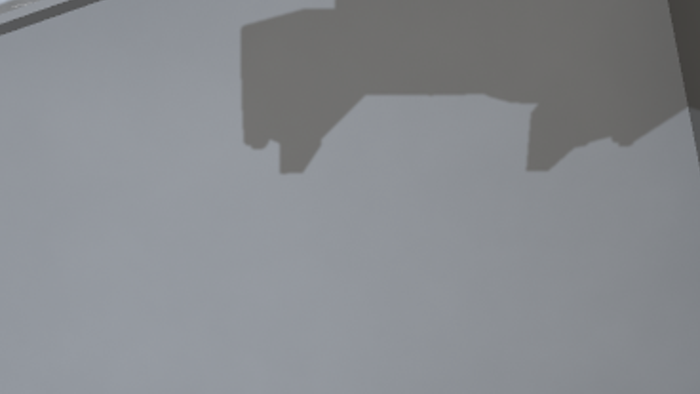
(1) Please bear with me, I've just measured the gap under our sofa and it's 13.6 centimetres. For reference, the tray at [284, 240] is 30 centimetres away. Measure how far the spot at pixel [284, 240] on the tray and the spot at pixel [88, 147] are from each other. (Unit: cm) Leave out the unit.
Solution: 8.5
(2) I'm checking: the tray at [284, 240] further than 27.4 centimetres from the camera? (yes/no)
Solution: Yes.
